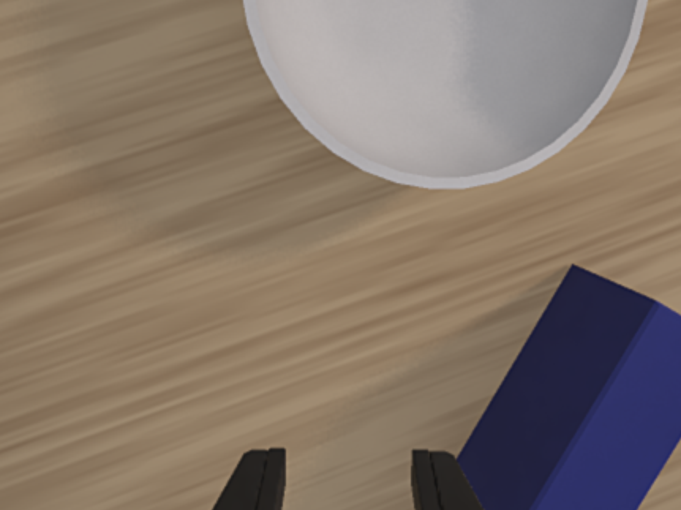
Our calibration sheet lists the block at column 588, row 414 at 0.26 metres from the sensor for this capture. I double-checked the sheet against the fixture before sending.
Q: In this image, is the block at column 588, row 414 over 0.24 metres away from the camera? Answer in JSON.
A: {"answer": true}
